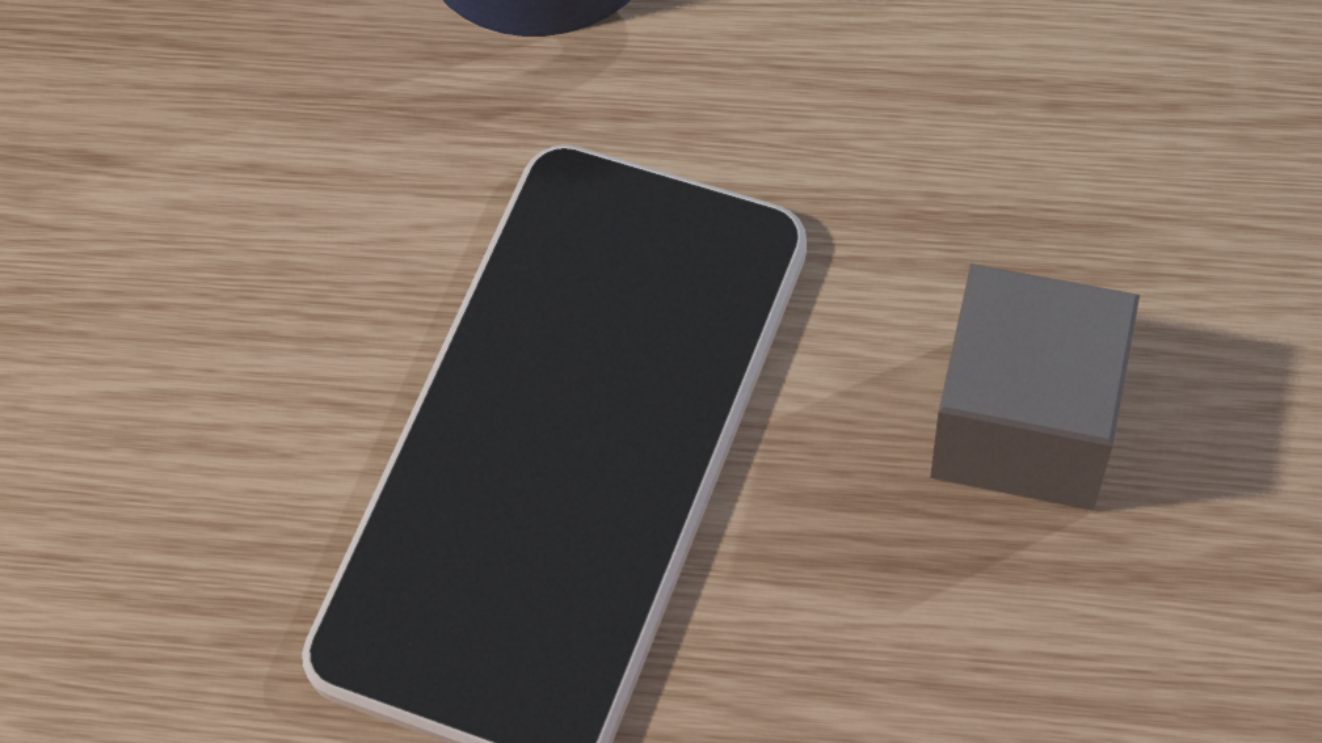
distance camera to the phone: 20.5 inches
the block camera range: 19.2 inches
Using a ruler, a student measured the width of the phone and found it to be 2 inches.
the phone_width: 2 inches
